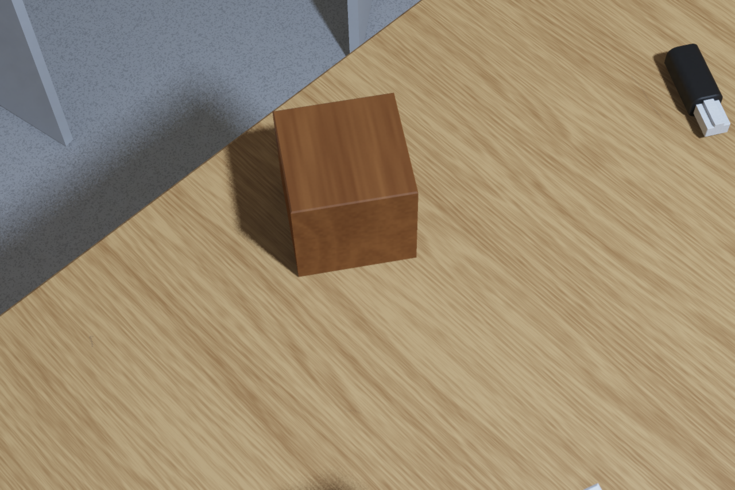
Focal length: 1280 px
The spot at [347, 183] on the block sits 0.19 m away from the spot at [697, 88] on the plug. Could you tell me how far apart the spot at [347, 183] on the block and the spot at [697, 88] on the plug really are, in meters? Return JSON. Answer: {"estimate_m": 0.19}
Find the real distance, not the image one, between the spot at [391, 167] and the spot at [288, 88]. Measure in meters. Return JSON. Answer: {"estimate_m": 1.267}
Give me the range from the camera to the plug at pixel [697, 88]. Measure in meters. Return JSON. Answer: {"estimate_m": 0.619}
